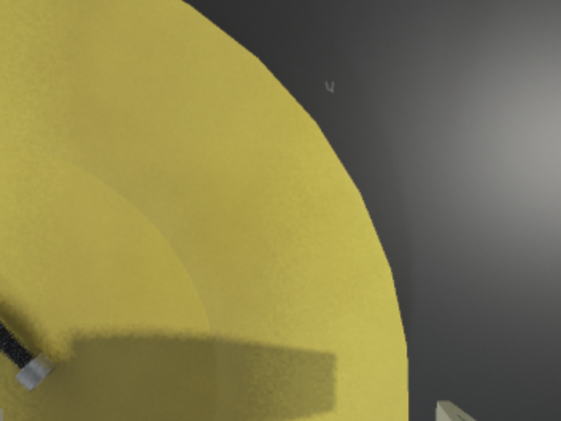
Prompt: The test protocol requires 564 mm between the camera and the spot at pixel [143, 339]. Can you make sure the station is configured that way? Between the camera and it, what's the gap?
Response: Around 153 mm

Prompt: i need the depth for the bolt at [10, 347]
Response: Around 146 mm

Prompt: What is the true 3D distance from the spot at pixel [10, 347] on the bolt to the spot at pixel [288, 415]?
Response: Around 77 mm

